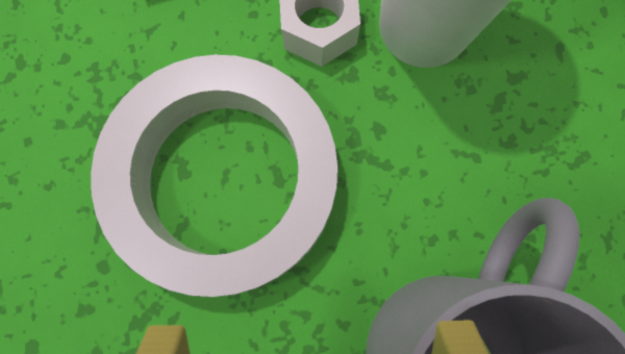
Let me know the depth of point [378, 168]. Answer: 21.7 cm
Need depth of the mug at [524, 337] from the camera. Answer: 19.1 cm
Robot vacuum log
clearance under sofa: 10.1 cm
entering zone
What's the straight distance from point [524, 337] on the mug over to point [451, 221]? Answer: 6.1 cm
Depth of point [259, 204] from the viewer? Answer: 21.4 cm
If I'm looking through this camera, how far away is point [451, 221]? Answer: 21.1 cm
